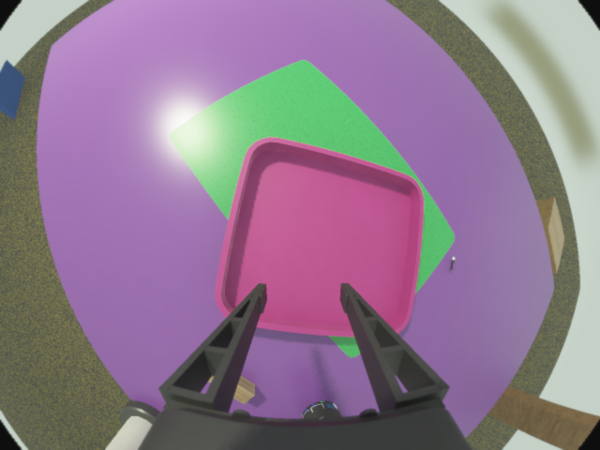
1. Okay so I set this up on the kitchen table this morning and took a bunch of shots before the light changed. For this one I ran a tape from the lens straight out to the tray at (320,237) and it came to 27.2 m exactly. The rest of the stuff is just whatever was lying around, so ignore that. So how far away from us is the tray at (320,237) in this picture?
I think there's been a mix-up: it looks like 27.2cm, not 27.2 m.
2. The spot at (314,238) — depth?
27.1cm
